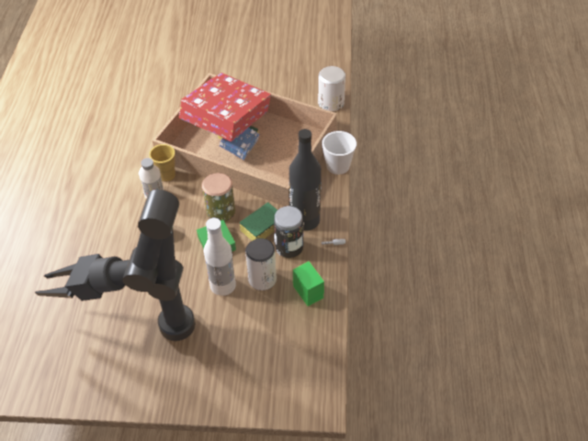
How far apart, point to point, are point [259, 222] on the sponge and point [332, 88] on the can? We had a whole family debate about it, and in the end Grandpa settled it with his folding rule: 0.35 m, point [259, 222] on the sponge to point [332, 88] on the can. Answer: 0.35 m
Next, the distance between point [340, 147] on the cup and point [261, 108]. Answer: 0.18 m
